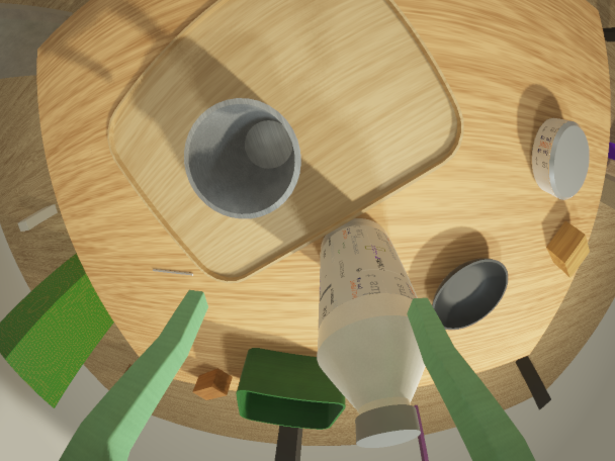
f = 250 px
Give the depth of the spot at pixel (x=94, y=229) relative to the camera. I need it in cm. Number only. 25
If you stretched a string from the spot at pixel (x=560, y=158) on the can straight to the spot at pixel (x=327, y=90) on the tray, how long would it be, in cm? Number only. 23
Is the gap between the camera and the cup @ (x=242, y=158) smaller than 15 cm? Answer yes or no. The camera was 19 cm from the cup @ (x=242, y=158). no
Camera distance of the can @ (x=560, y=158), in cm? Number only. 14
